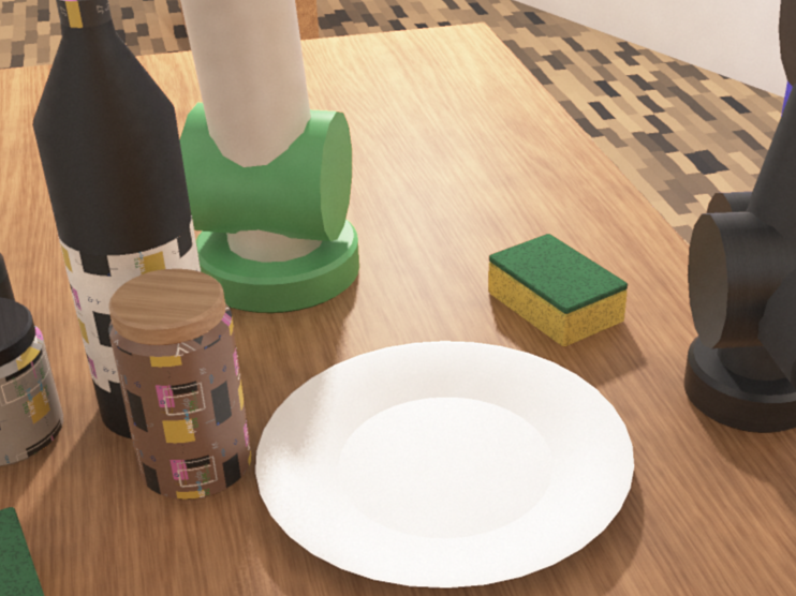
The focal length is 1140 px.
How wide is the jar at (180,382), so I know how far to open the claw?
7.5cm

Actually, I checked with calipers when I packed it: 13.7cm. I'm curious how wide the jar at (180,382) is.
13.7cm

